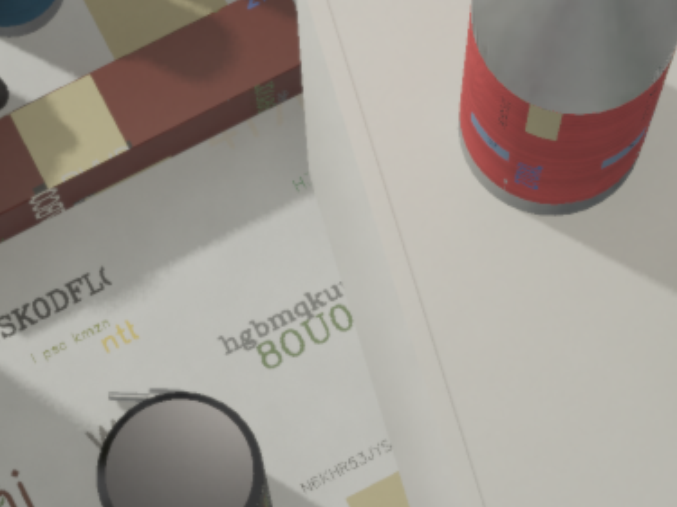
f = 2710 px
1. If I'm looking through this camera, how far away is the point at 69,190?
46.9 inches
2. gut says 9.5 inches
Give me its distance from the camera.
46.9 inches
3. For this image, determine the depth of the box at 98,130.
46.7 inches
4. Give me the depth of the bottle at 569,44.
30.7 inches
